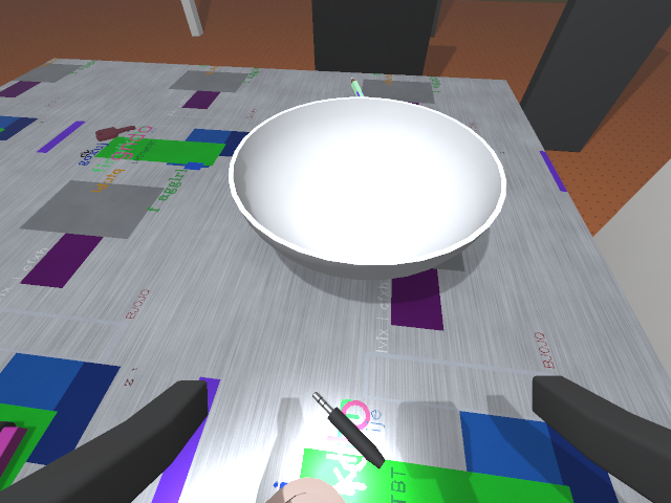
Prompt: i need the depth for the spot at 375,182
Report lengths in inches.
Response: ~11.2 in

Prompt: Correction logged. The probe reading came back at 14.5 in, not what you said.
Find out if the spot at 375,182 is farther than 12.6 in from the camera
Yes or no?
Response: yes

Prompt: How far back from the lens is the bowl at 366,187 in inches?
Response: ~14.4 in

